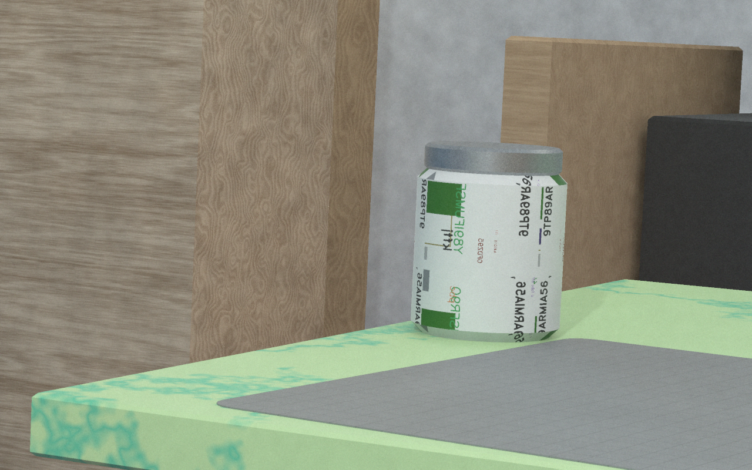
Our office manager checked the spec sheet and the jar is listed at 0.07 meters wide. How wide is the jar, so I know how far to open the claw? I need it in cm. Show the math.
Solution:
Physical size = 7.0 cm (given)
There's nothing to calculate: the width is 7.0 cm.
